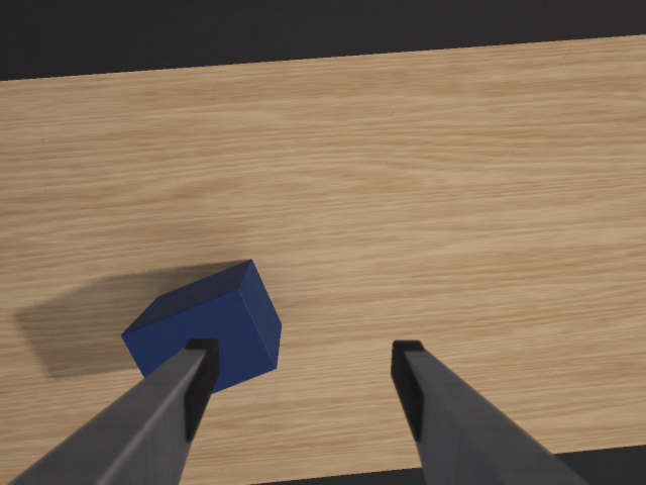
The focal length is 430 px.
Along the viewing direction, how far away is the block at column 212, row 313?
20.5 centimeters.
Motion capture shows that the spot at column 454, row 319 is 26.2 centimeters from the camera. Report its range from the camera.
26.2 centimeters.
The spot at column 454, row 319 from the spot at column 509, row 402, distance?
7.1 centimeters.
